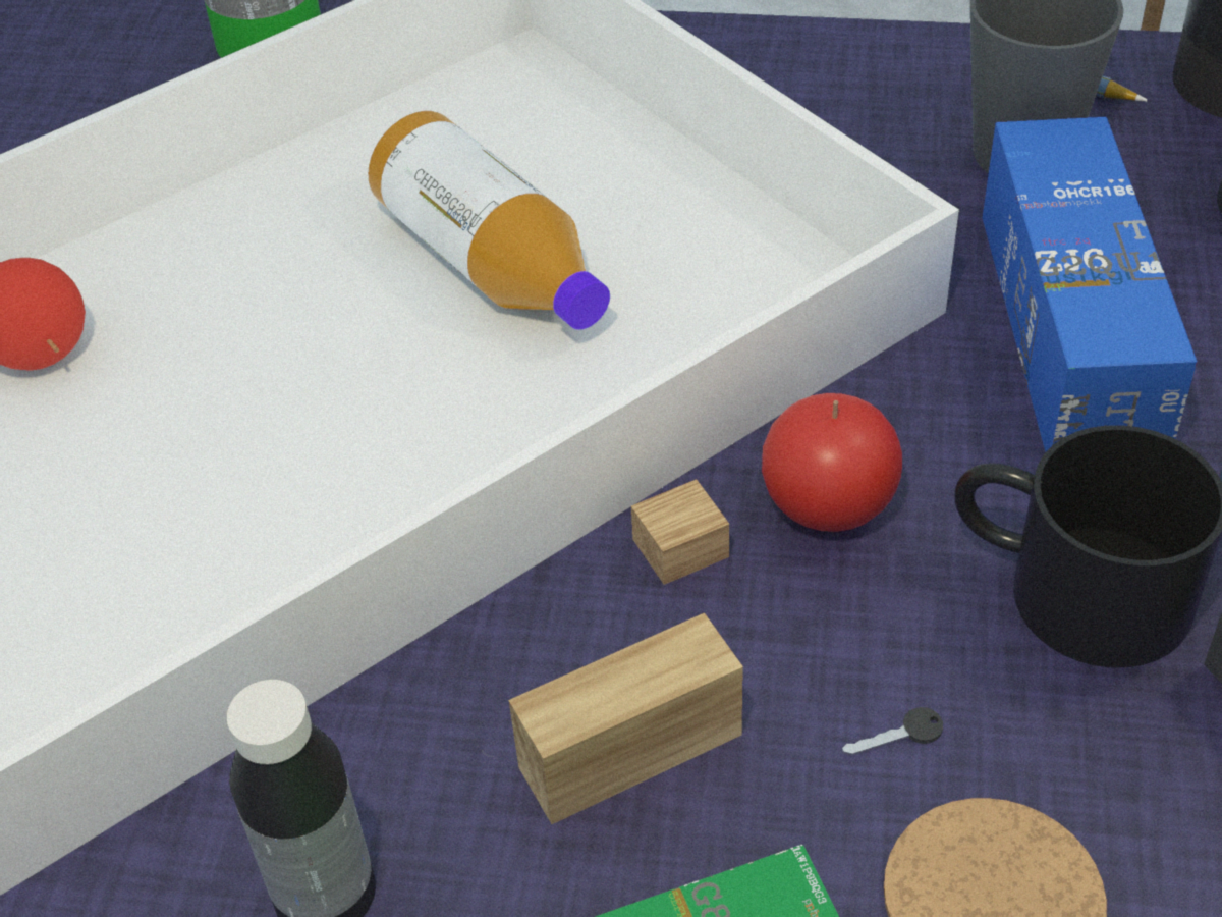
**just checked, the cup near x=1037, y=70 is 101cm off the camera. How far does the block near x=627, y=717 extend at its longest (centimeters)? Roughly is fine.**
~11cm

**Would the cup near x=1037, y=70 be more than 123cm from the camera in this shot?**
no

